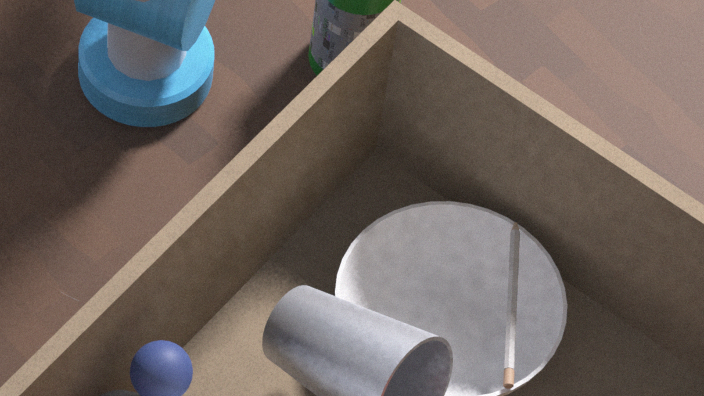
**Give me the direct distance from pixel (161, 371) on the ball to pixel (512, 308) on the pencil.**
~0.28 m

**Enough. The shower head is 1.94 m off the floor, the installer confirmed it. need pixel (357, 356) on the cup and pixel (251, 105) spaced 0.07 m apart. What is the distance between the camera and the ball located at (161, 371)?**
Somewhere near 1.74 m.

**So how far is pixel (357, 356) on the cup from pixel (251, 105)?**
It comes to 0.33 m.

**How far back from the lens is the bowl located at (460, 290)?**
Somewhere near 1.95 m.

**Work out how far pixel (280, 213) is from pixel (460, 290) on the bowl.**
It comes to 0.15 m.

